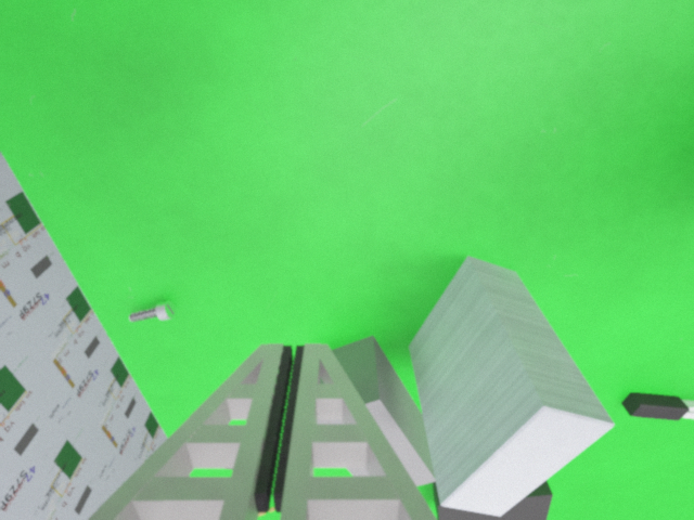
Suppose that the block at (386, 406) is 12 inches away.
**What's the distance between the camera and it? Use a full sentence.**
The block at (386, 406) has a depth from the camera of 12 inches.

